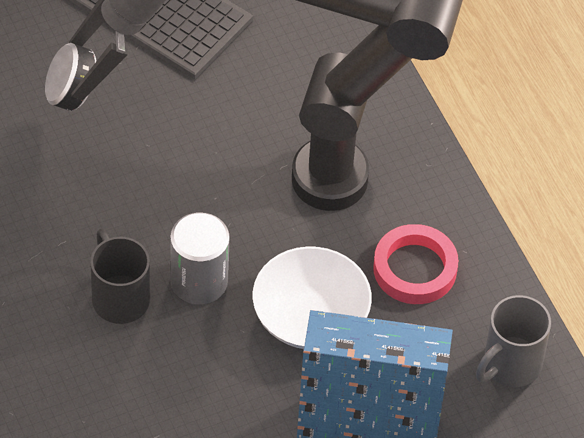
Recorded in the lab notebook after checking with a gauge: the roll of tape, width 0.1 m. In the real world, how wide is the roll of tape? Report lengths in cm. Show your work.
Actual size = 10.0 cm (as stated)
Answer: 10.0 cm
